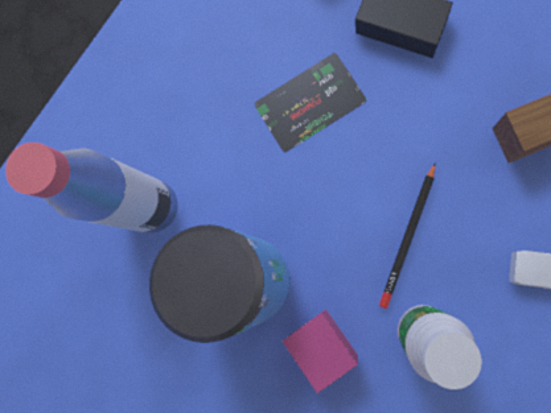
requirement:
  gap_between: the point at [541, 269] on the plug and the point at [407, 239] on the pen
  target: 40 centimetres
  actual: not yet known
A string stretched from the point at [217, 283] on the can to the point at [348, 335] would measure 14.1 centimetres.
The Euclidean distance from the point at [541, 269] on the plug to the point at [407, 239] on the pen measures 10.4 centimetres.
